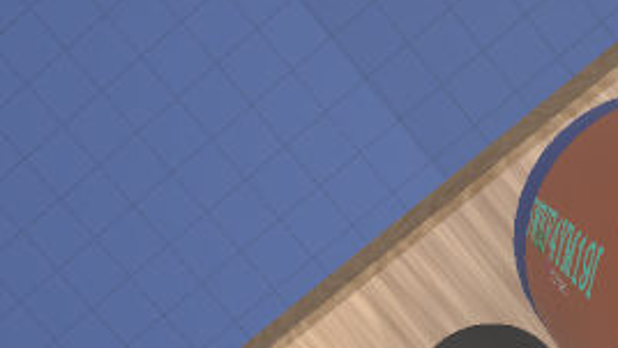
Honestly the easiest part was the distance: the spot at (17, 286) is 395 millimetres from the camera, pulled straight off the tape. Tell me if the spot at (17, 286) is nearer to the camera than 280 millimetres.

no

